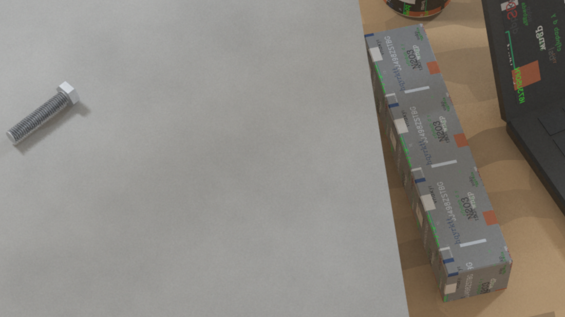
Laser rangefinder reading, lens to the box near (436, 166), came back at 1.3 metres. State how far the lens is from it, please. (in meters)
The camera is 1.3 metres from the box near (436, 166).
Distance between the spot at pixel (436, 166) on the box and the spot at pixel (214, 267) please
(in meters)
Straight line: 0.328 metres.
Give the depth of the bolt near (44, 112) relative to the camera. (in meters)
1.087 metres from the camera.
